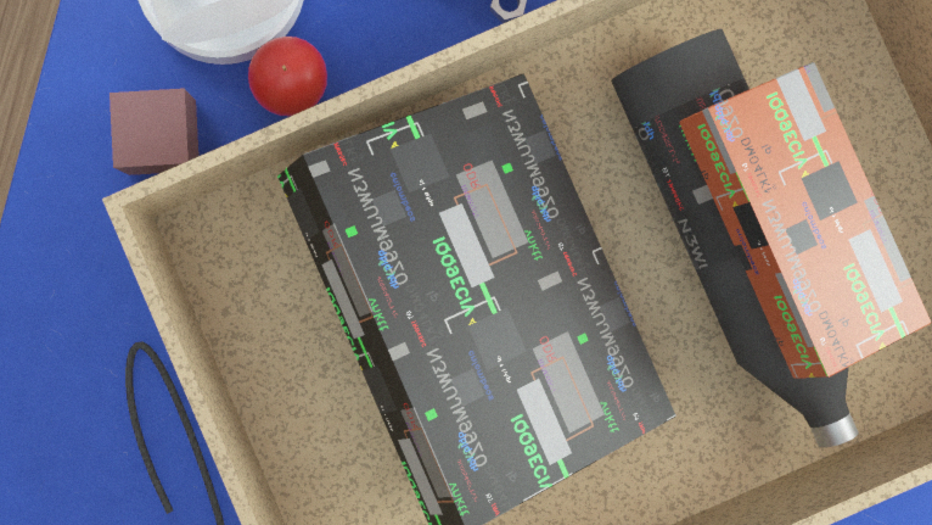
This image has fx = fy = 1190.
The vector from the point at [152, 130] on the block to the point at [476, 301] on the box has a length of 271 millimeters.
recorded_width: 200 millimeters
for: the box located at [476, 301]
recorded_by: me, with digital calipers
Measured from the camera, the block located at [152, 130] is 889 millimeters away.
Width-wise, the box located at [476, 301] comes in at 200 millimeters.
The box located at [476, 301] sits 835 millimeters from the camera.
